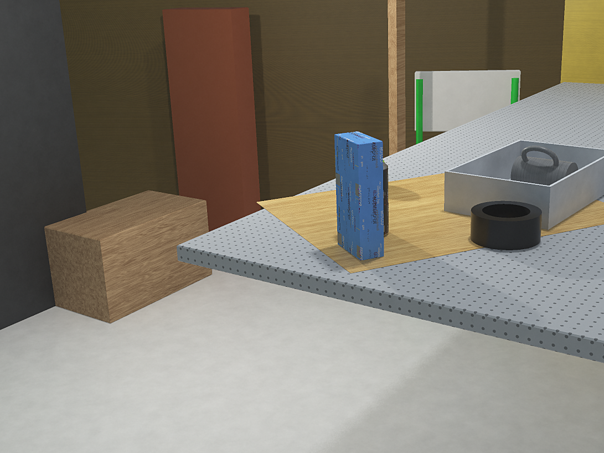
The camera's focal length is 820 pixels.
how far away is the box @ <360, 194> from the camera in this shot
4.1 ft.
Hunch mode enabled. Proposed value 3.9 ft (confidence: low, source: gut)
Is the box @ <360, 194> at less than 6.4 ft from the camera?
Yes.
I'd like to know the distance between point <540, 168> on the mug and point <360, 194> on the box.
1.5 ft.
